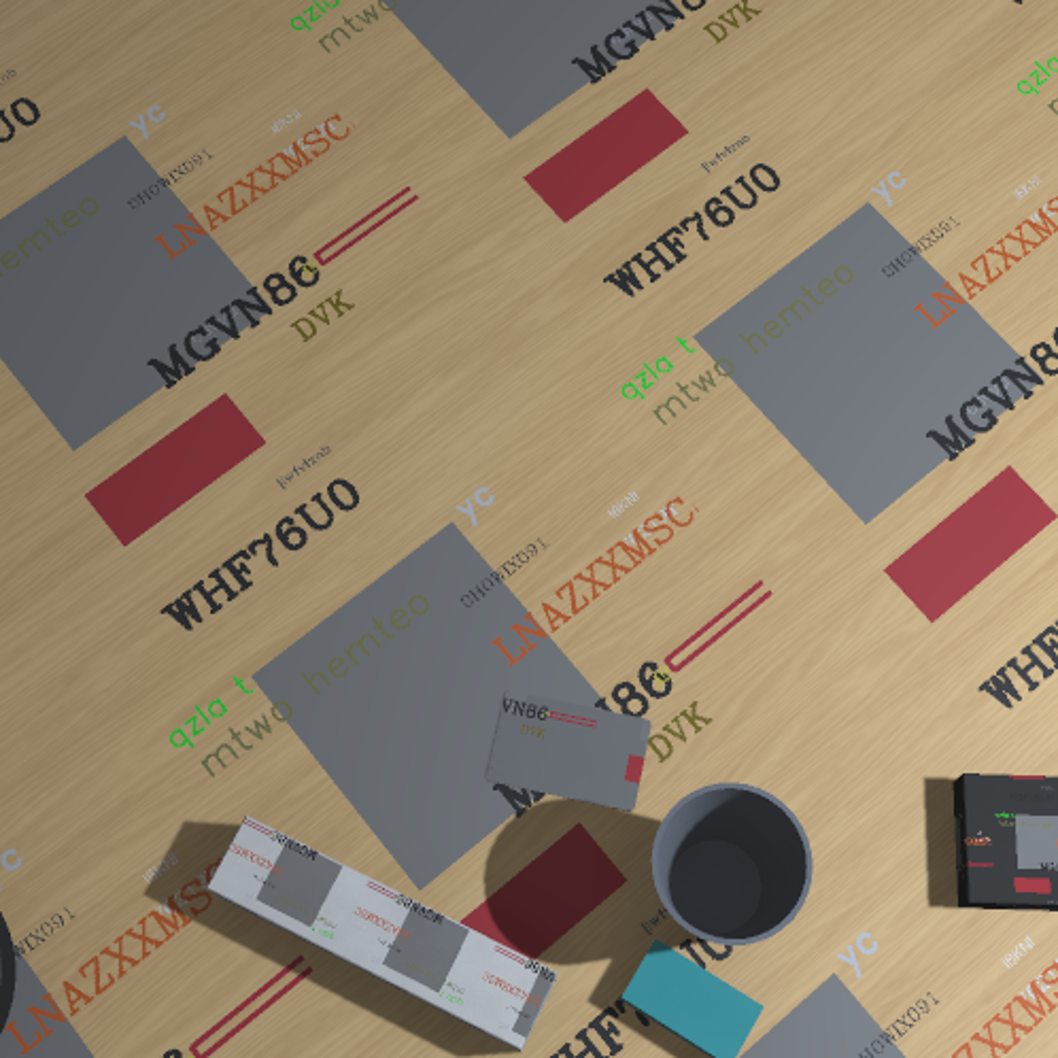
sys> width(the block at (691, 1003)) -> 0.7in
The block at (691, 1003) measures 0.7in across.
